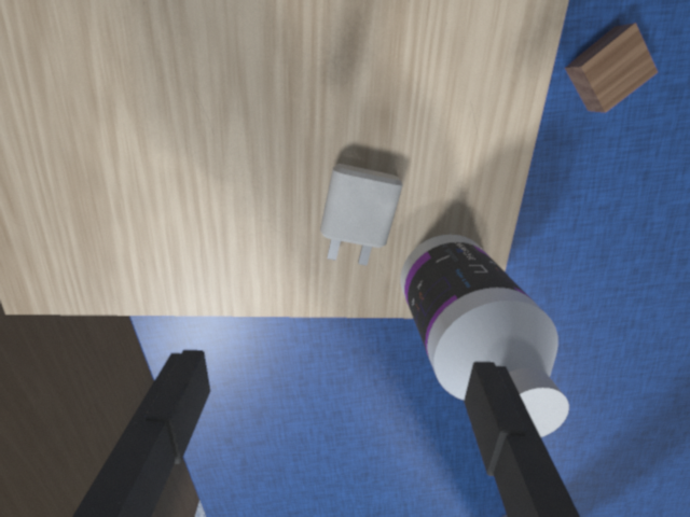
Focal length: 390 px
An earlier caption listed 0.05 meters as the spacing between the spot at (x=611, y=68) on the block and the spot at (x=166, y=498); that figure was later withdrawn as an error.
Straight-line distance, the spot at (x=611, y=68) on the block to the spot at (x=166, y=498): 1.19 meters.
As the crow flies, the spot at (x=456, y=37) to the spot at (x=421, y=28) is 0.02 meters.
